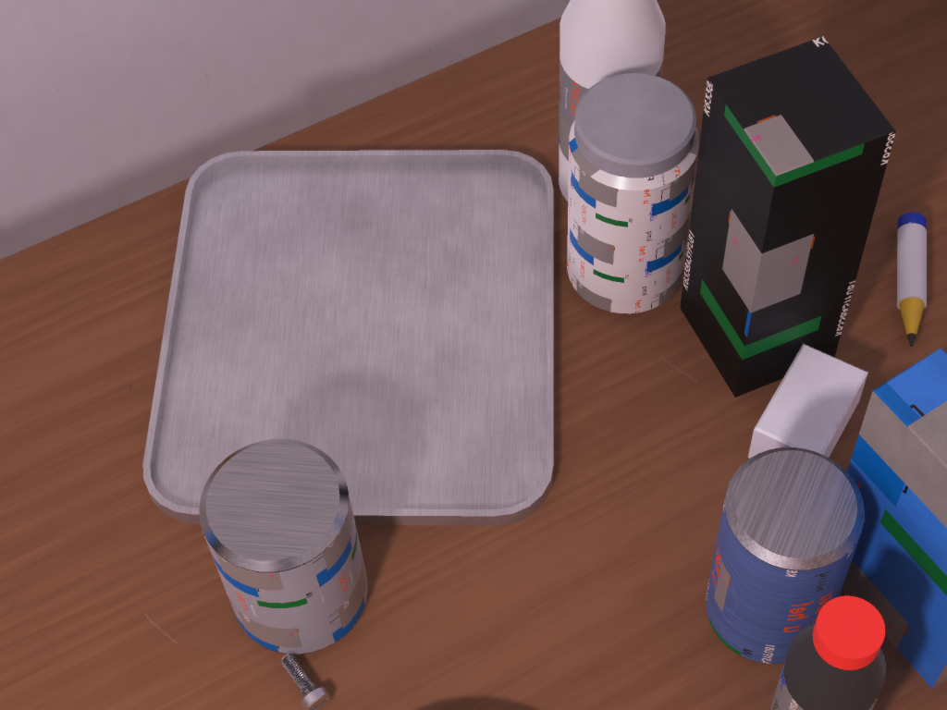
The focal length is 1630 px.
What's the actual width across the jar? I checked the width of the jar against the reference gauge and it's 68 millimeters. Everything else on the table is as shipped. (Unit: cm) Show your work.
Physical size ≈ 6.8 cm (your figure)
So the width is 6.8 cm.
